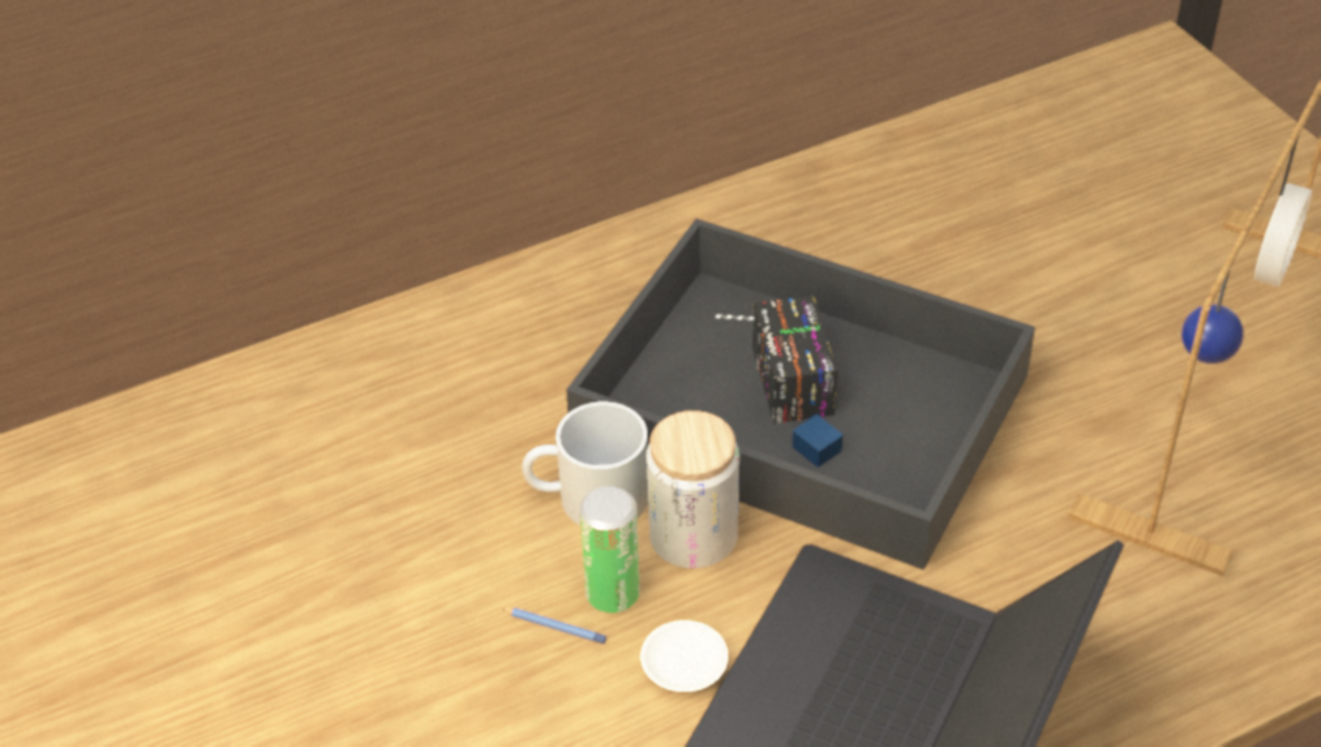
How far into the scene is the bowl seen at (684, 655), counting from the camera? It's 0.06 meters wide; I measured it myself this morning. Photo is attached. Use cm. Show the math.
Real size = 6.0 cm (your figure)
Edges: (642, 655), (726, 655)
Apparent size = 726 - 642 = 84 px
Focal length ≈ 1950 px
Distance = focal length · real size / apparent size = 1950 · 6.0 / 84 = 139.3 cm
